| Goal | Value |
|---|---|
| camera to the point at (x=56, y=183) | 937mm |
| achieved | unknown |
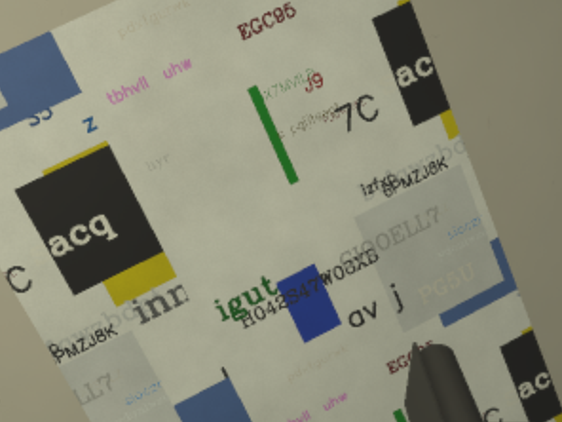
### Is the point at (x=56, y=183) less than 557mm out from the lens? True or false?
True

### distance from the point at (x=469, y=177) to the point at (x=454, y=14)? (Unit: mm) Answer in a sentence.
I'd say 73mm.

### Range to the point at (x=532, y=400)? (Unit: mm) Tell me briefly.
Approximately 339mm.

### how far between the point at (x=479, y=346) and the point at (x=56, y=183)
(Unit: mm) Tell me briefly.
Straight line: 214mm.

